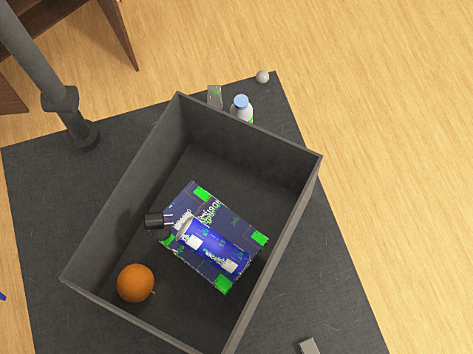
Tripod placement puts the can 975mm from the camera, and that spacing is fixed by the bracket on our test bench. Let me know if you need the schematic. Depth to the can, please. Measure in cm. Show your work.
Distance = 97.5 cm (given)
No estimate is needed, so the answer is 97.5 cm.
